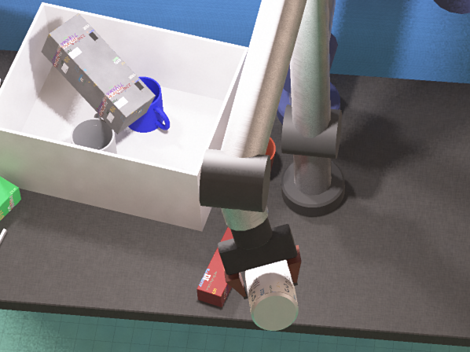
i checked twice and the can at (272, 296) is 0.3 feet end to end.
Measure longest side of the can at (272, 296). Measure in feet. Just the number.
0.3

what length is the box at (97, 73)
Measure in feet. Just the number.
0.6

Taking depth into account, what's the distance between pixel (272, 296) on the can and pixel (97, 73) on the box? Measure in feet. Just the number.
2.1

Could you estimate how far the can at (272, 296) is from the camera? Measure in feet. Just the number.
9.8

